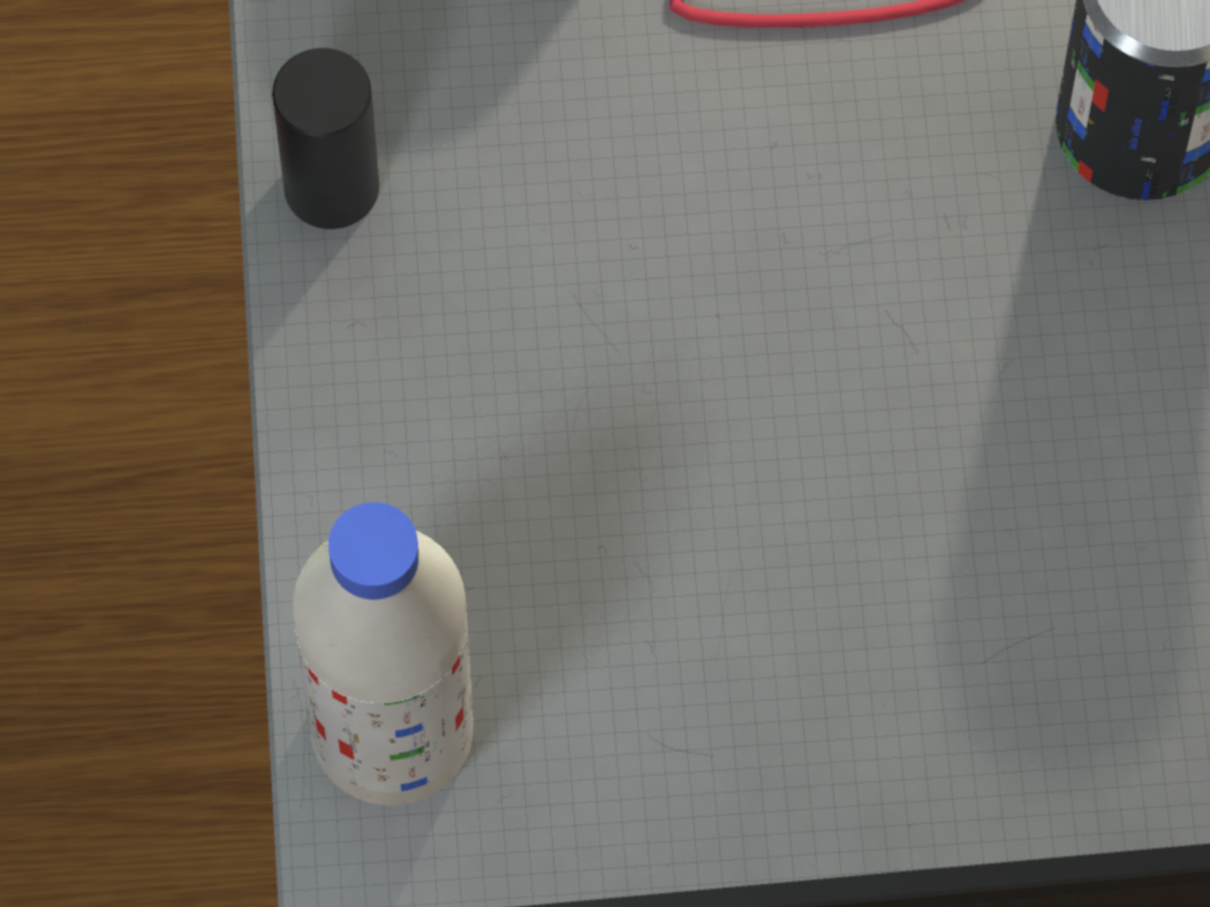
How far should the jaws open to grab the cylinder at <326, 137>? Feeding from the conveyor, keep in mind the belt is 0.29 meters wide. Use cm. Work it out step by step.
Depth ~ 196.9 cm
Edges: (278, 144), (375, 132)
Apparent size = sqrt((375 - 278)**2 + (144 - 132)**2) = 98 px
Focal length ~ 5340 px
Physical size = depth * apparent size / focal length = 196.9 * 98 / 5340 = 3.6 cm
